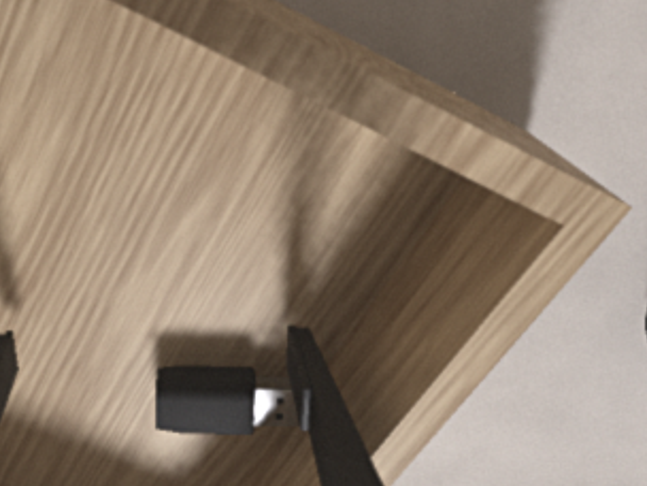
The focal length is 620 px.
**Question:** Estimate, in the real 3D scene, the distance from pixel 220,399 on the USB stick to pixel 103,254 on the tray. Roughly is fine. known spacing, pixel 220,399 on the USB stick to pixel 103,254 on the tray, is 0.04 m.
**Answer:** Straight line: 0.04 m.

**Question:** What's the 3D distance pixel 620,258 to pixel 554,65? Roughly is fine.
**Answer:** It comes to 0.05 m.

